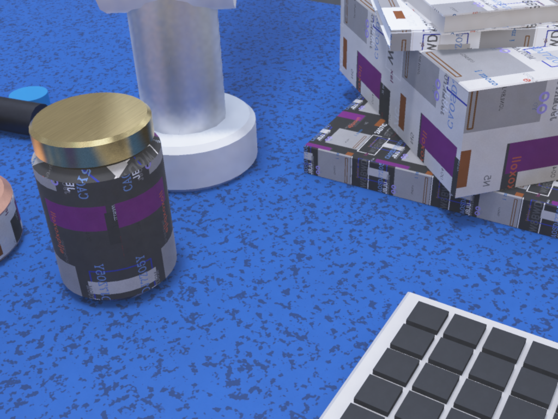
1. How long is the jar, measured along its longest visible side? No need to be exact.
11 cm
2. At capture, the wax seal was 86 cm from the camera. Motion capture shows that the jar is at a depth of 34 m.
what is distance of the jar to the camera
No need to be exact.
34 m can't be right. It looks like about 34 cm.
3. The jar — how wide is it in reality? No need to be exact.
6 cm
